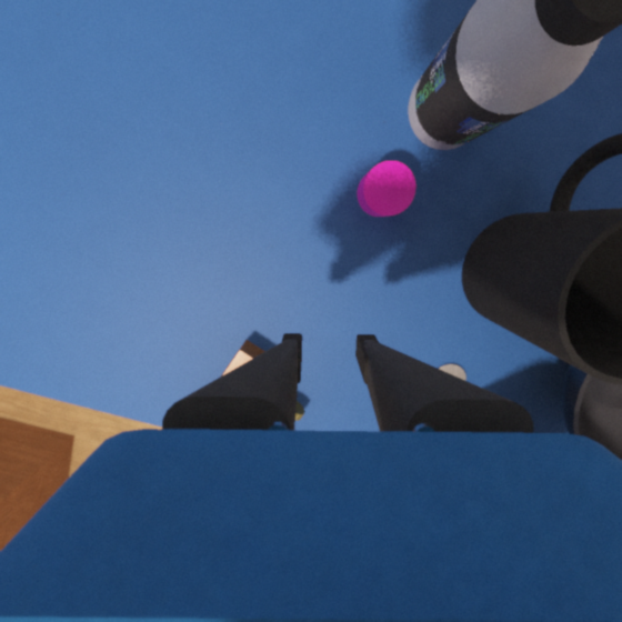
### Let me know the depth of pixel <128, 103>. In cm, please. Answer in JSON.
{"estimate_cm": 21.3}

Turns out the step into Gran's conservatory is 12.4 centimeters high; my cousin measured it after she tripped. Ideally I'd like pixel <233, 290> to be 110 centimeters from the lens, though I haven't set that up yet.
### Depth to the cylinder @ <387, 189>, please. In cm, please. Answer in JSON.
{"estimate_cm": 19.6}

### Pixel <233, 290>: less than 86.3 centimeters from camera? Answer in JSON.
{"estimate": true}

